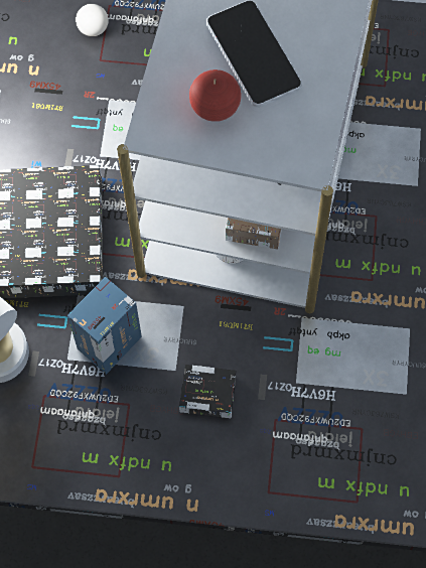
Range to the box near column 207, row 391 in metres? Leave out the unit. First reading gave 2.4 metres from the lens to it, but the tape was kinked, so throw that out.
2.17
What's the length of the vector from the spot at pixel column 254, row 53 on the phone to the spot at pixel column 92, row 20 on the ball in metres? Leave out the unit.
0.58
